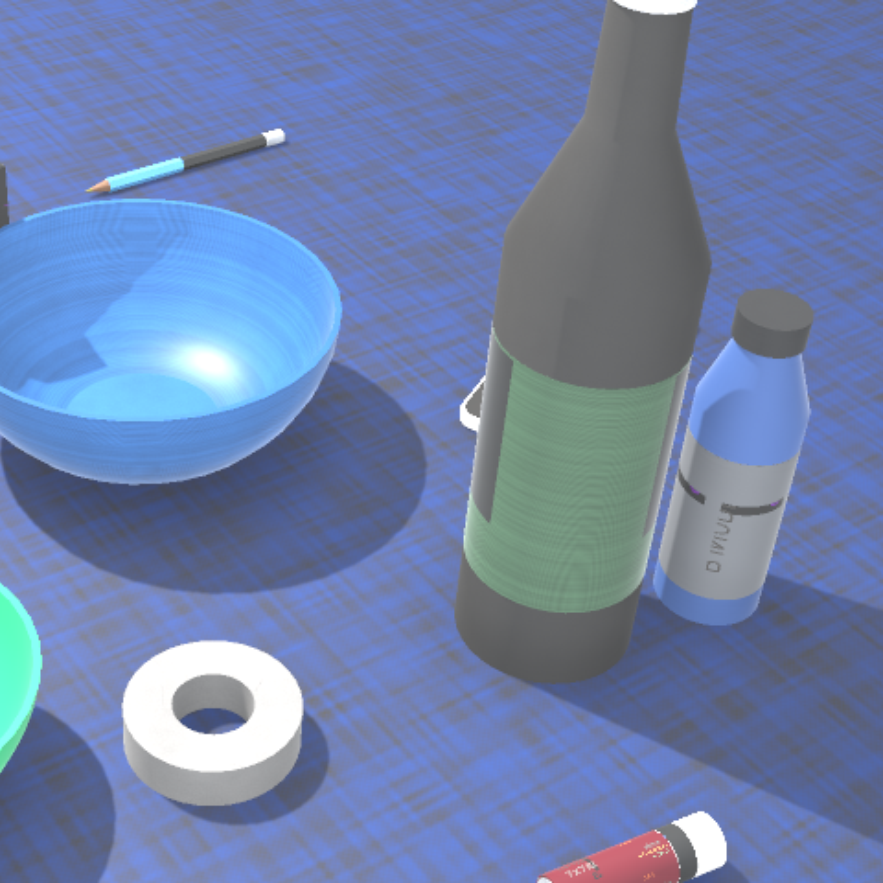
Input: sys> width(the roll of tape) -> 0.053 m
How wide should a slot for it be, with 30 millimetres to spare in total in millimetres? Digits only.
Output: 83
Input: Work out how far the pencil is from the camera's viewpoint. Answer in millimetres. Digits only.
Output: 827
